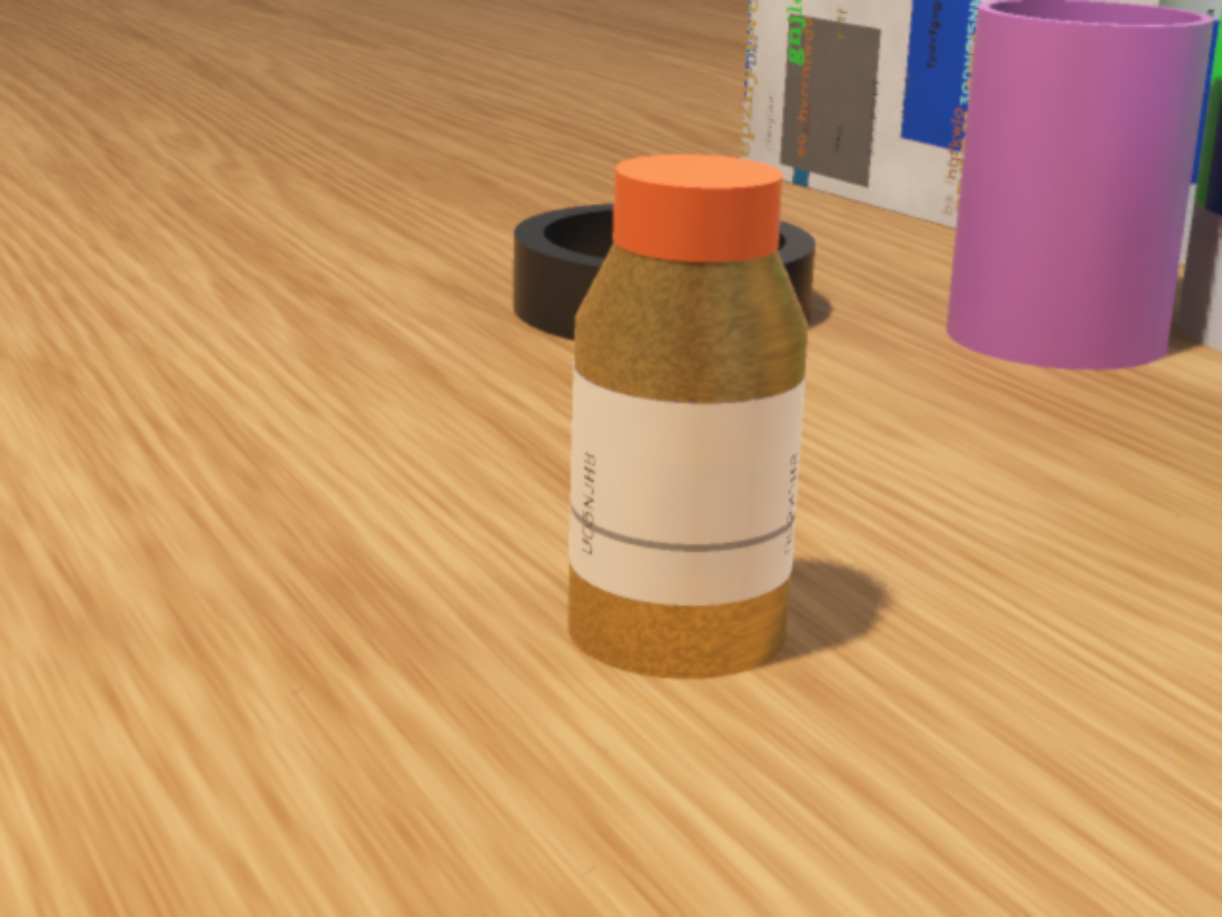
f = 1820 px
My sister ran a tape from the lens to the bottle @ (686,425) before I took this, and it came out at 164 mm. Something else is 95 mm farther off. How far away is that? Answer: 259 mm.
